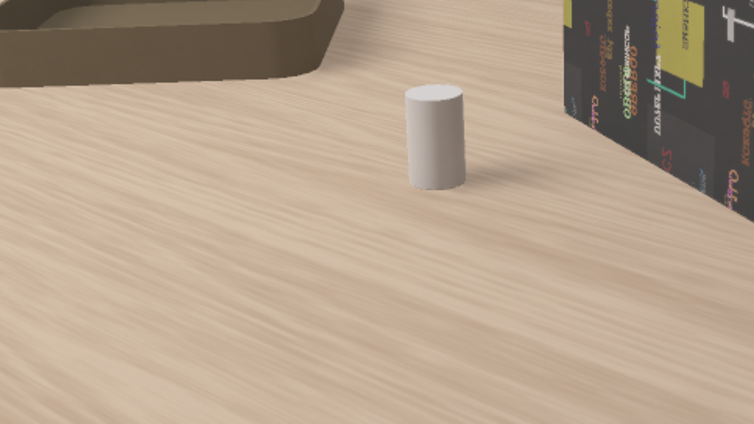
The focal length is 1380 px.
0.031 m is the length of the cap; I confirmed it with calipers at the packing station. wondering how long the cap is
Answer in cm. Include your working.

Real size ≈ 3.1 cm (given)
There's nothing to calculate: the length is 3.1 cm.
